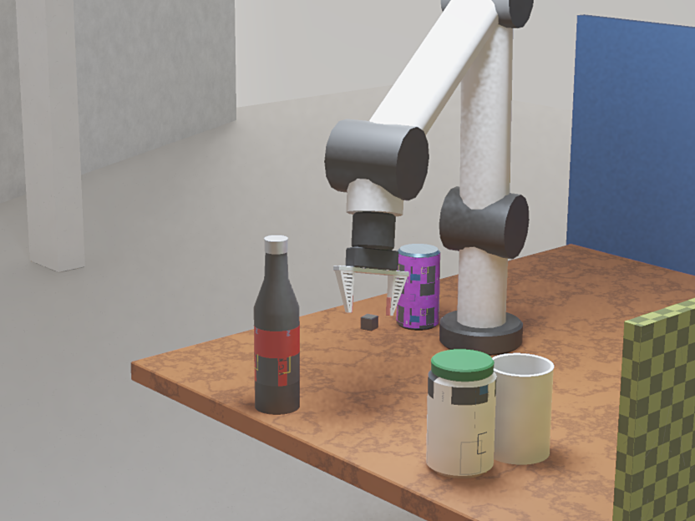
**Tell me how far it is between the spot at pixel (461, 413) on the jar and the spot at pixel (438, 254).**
0.56 m.

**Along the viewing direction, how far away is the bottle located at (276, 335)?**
1.89 m.

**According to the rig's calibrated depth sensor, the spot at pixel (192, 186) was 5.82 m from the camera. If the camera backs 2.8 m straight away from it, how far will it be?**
8.62 m.

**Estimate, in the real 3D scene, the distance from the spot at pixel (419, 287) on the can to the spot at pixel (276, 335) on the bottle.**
0.4 m.

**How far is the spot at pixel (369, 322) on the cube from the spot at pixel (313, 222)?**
3.05 m.

